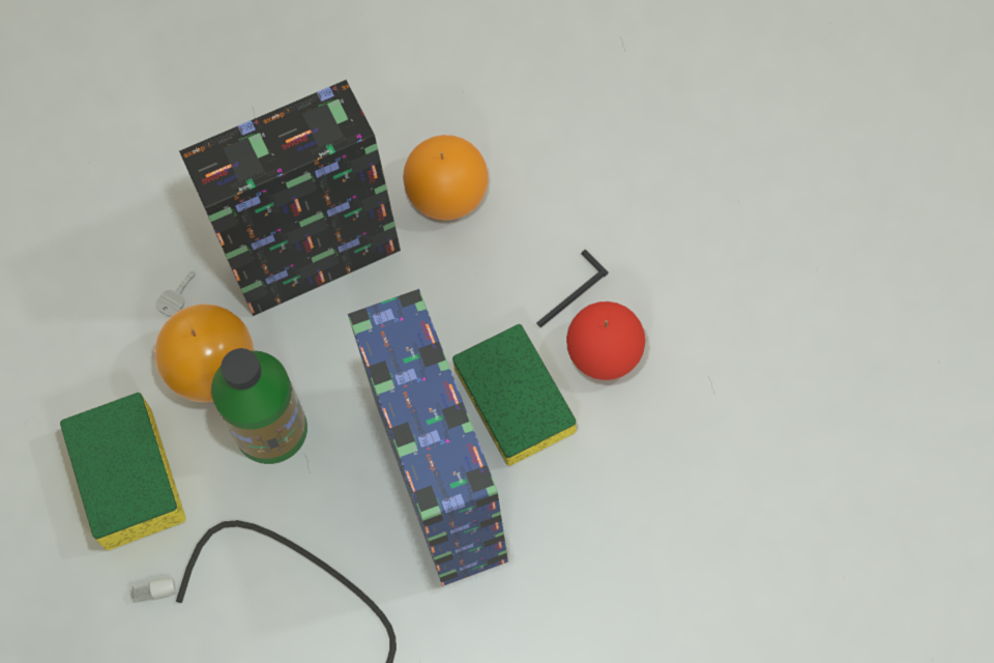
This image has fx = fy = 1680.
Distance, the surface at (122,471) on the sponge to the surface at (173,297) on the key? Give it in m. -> 0.18 m
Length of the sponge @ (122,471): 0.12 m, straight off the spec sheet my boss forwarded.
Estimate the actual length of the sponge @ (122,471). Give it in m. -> 0.12 m
